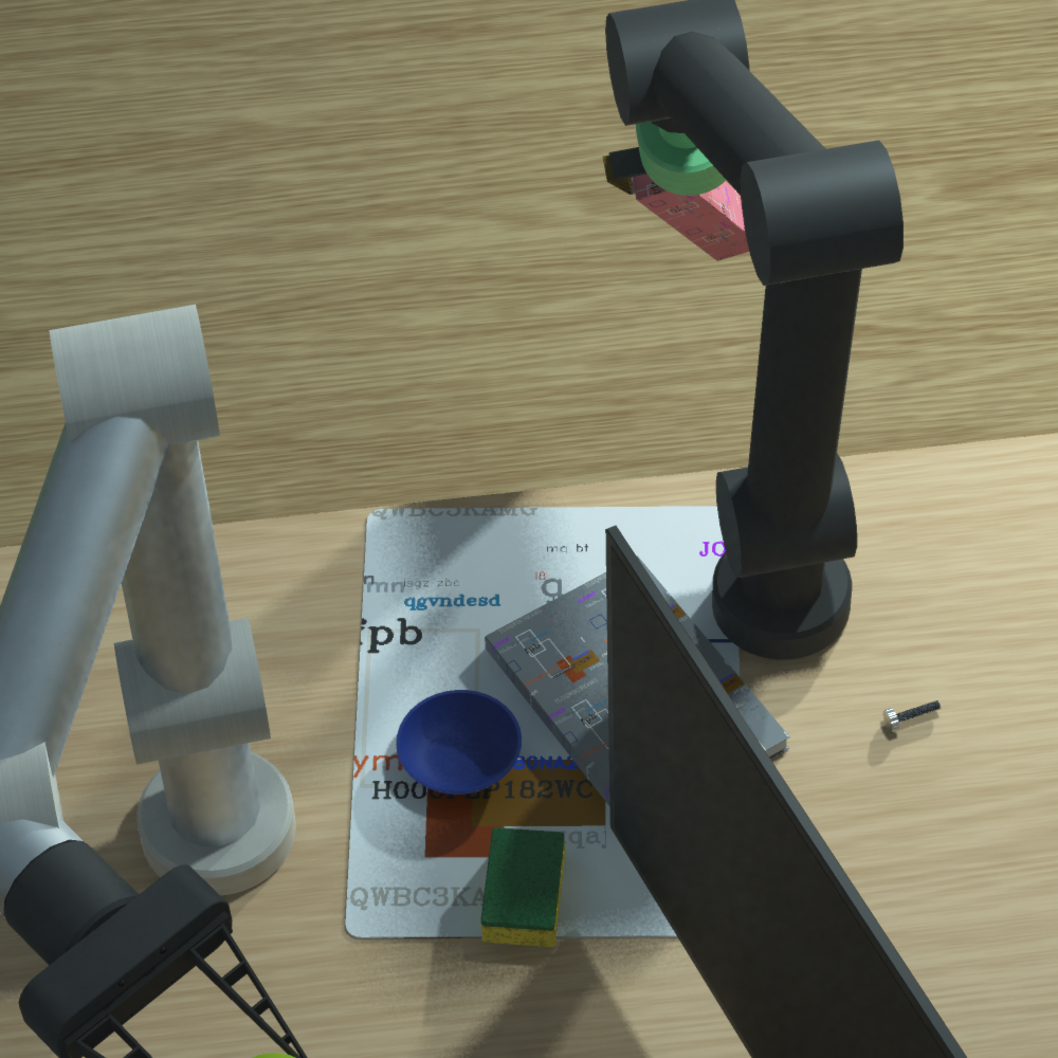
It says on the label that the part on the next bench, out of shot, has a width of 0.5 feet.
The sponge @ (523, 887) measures 0.2 feet across.
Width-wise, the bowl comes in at 0.3 feet.
